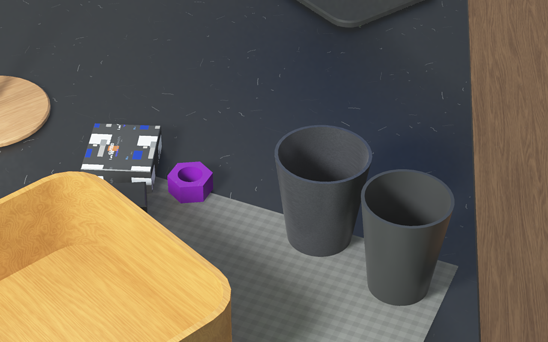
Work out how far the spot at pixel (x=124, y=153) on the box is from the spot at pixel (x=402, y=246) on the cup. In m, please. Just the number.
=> 0.32
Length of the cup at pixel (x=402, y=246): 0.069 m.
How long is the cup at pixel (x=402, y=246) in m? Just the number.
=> 0.069
